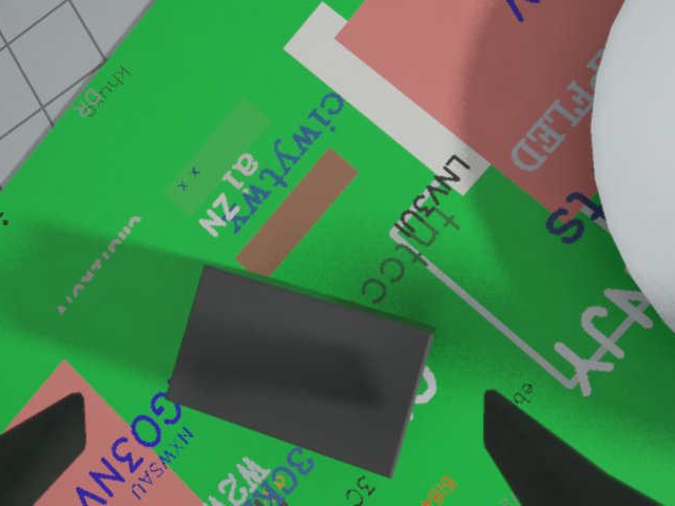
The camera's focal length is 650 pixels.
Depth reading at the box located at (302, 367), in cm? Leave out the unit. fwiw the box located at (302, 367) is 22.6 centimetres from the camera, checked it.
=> 22.6
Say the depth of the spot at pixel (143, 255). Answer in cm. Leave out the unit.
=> 30.1
